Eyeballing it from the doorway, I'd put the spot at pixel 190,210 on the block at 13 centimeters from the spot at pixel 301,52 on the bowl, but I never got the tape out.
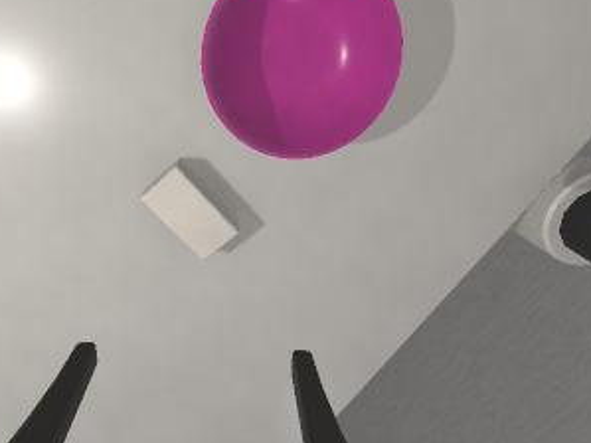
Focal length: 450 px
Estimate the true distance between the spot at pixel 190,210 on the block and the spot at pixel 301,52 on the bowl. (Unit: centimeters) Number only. 15.3
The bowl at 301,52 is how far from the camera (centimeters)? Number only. 35.5
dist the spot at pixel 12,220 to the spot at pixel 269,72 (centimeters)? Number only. 26.5
